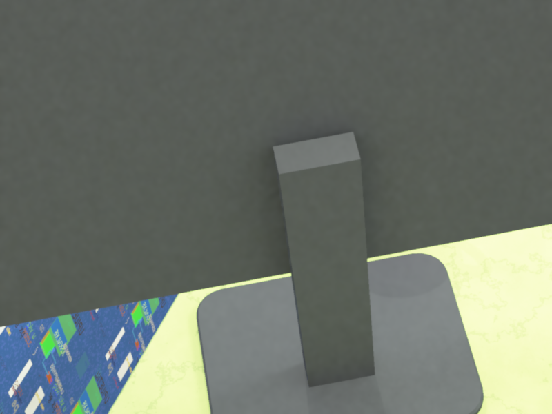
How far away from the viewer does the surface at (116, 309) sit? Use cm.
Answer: 165.4 centimetres
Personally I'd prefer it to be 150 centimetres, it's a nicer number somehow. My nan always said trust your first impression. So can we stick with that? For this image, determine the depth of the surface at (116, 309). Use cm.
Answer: 165.4 centimetres
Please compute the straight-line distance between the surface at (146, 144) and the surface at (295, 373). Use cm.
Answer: 30.2 centimetres
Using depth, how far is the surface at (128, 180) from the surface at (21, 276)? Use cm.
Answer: 12.4 centimetres
